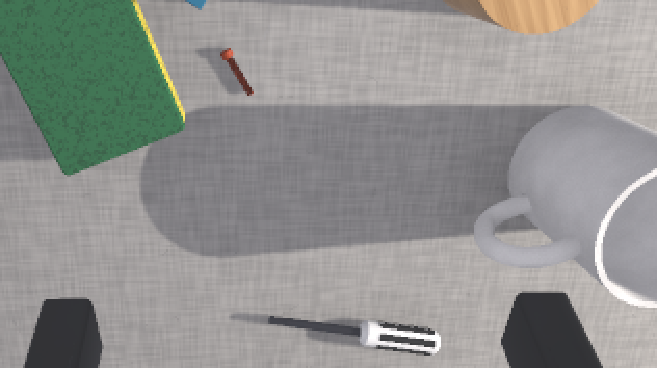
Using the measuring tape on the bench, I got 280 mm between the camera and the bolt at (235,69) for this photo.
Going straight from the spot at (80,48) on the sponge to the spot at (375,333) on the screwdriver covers 189 mm.
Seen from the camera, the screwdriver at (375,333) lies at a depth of 332 mm.
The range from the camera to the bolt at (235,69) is 280 mm.
